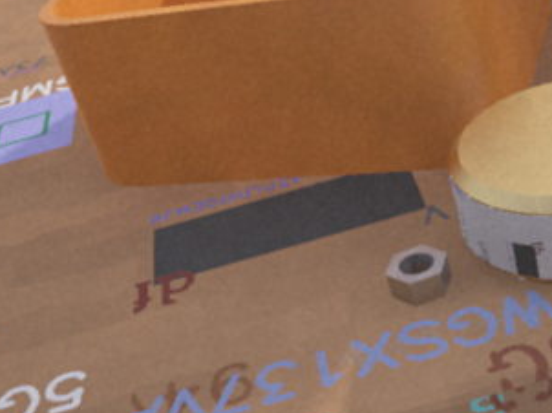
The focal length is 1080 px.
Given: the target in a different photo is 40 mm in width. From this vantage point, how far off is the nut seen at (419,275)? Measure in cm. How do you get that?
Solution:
Real size ≈ 2.0 cm
Edges: (390, 283), (448, 267)
Apparent size = √((448 − 390)² + (283 − 267)²) = 60 px
Depth = focal length × real size / apparent size = 1080 × 2.0 / 60 = 36.0 cm
